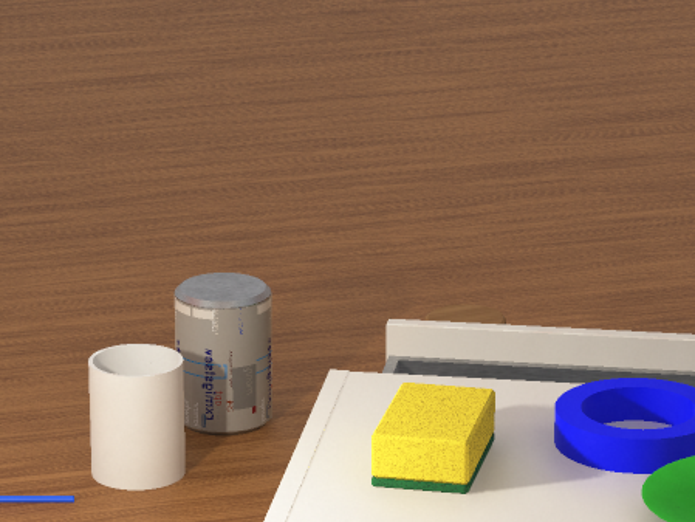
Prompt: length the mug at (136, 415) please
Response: about 0.11 meters

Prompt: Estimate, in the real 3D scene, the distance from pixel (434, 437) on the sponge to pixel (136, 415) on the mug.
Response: about 0.45 meters

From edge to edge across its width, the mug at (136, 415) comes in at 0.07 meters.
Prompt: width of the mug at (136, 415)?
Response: 0.07 meters

